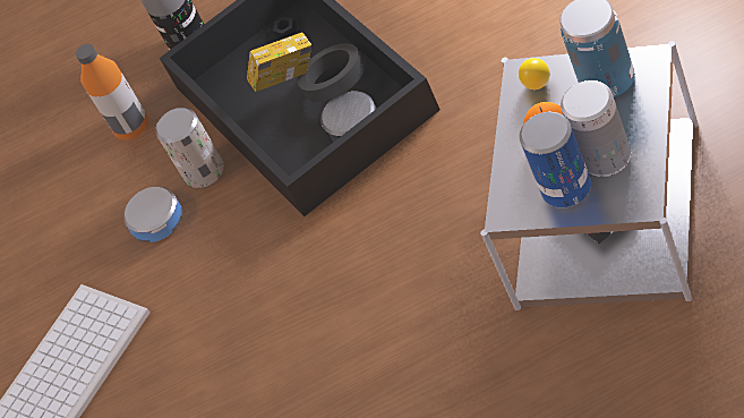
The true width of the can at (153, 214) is 0.09 m.
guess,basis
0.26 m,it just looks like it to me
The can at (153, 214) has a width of 0.09 m.
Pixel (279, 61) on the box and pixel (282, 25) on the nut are 0.2 m apart.
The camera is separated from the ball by 2.55 m.
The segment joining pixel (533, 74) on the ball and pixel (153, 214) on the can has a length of 0.65 m.
